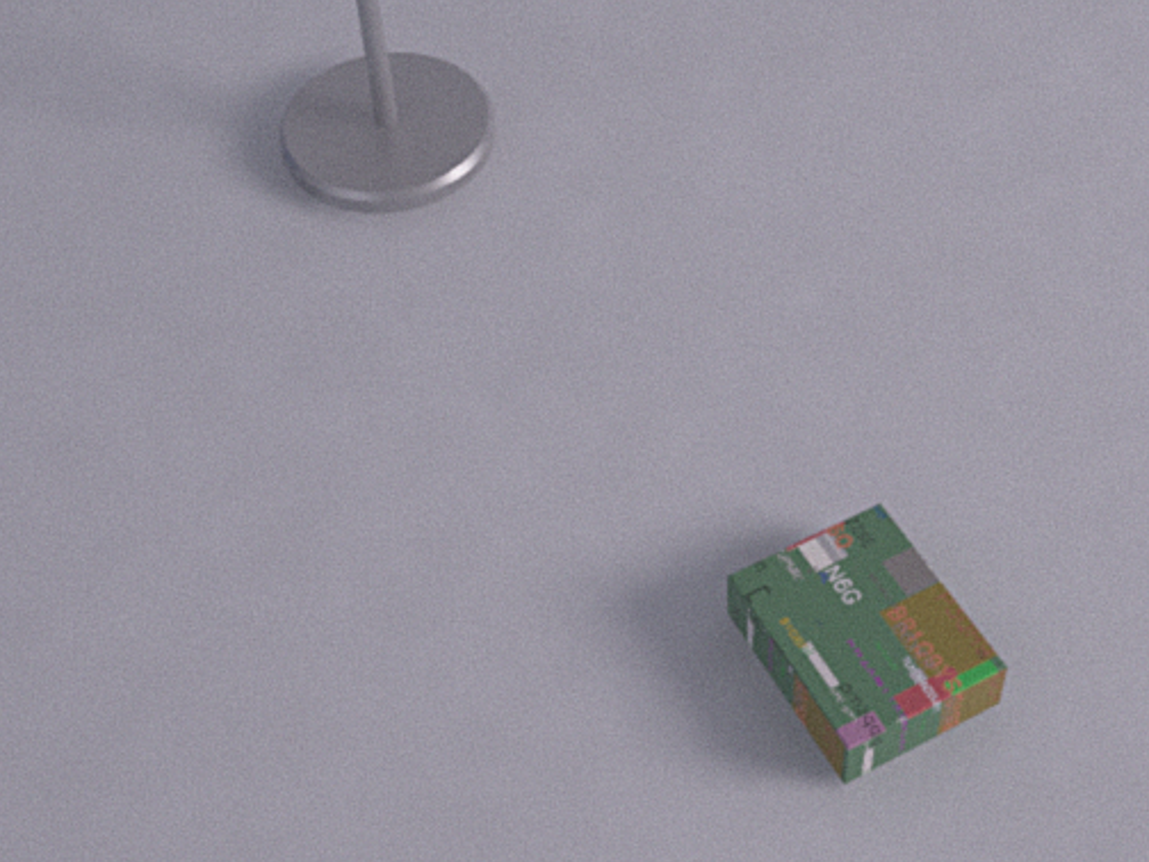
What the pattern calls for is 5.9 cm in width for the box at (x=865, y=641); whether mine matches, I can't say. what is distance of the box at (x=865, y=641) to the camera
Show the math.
Actual size ≈ 7.6 cm
Endpoints: (782, 694), (942, 585)
Apparent size = √((942 - 782)² + (694 - 585)²) = 194 px
Focal length ≈ 2000 px
Distance = focal length · actual size / apparent size = 2000 · 7.6 / 194 = 78.4 cm
